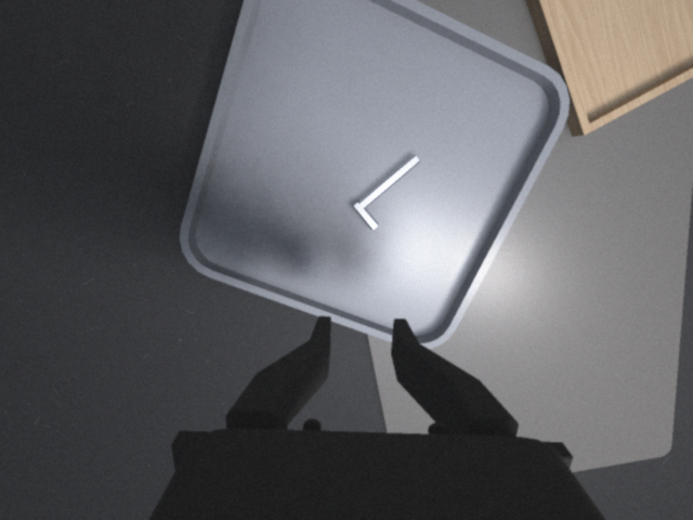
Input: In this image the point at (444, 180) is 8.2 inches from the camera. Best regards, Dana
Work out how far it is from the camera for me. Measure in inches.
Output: 8.2 inches
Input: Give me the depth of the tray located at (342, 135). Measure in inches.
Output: Approximately 7.9 inches
